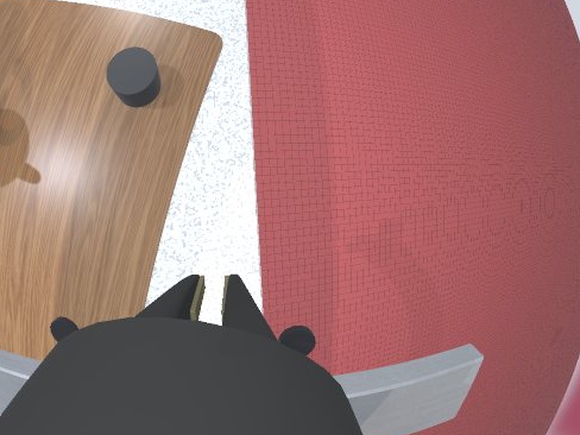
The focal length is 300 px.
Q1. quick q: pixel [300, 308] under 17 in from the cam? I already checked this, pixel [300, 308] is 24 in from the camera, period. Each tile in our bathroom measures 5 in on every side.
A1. no

